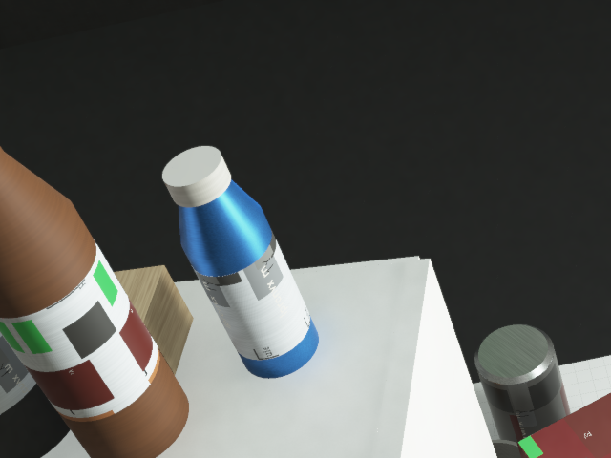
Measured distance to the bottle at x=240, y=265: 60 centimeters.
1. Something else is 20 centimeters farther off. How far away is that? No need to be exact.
It works out to 80 centimeters.
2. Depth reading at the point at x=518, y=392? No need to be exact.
101 centimeters from the camera.
